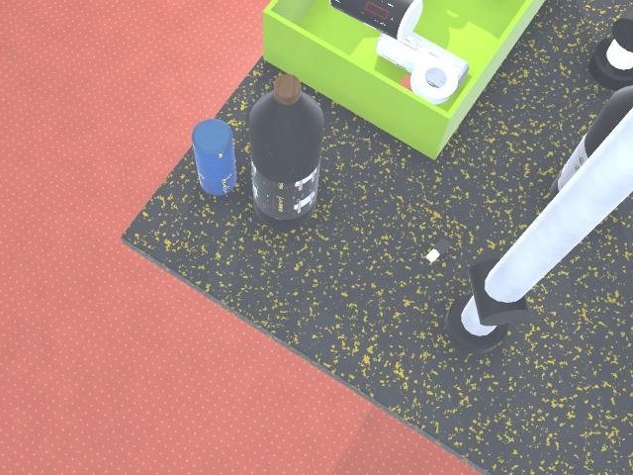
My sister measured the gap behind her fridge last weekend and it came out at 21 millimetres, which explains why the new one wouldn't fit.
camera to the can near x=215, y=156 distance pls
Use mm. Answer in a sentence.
The can near x=215, y=156 has a depth from the camera of 1147 millimetres.

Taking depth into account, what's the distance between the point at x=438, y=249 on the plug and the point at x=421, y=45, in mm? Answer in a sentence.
Going straight from the point at x=438, y=249 on the plug to the point at x=421, y=45 covers 305 millimetres.

